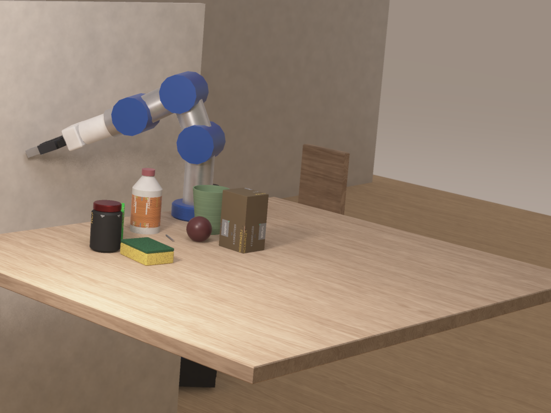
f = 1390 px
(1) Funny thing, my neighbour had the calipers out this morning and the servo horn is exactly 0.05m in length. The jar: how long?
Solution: 0.11m
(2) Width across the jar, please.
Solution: 0.06m
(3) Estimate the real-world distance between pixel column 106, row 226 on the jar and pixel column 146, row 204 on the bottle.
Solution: 0.21m
